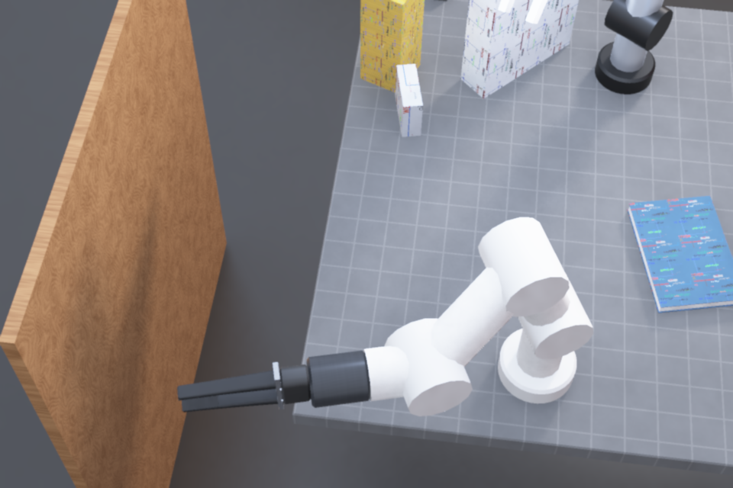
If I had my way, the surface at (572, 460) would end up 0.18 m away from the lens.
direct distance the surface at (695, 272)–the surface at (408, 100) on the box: 0.48 m.
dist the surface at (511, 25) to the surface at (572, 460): 1.07 m.
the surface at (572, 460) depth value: 2.41 m.
